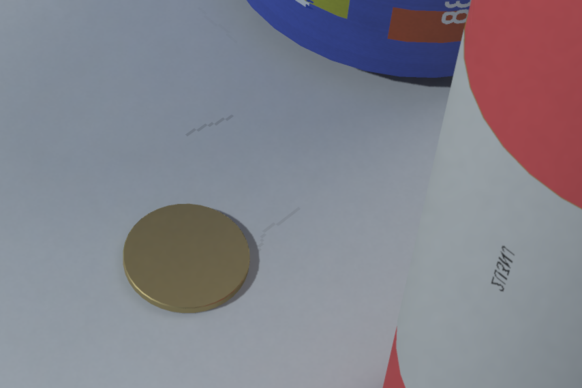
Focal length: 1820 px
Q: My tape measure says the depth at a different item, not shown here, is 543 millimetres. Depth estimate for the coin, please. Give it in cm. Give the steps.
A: Physical span: about 2.5 cm
Edges: (123, 258), (249, 258)
Span in the image = 249 - 123 = 126 px
Depth = focal length * physical span / span in the image = 1820 * 2.5 / 126 = 36.1 cm
